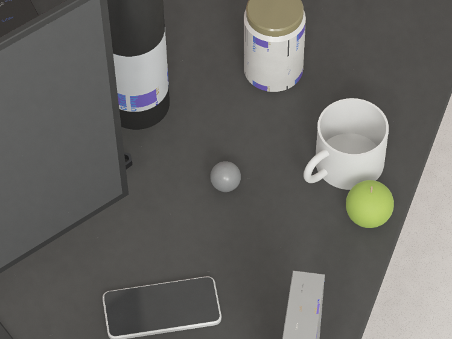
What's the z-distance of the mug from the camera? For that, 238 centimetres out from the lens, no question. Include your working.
Distance from the camera = 238.0 cm (from the question)
There's nothing to calculate: the depth is 238.0 cm.
